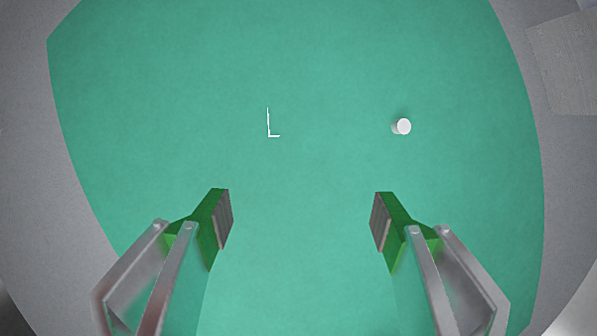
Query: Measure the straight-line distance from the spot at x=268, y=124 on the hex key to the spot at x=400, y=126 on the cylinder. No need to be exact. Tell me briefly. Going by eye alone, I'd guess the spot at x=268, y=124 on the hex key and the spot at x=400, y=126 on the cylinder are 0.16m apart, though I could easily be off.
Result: Estimated: 0.18m.
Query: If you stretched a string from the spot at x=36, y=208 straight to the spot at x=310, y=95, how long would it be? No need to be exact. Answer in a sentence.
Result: It comes to 2.19m.
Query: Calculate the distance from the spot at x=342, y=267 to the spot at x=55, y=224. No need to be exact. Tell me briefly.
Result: Just about 1.96m.
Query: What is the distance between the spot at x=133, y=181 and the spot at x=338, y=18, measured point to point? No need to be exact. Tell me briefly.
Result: Roughly 0.4m in a straight line.
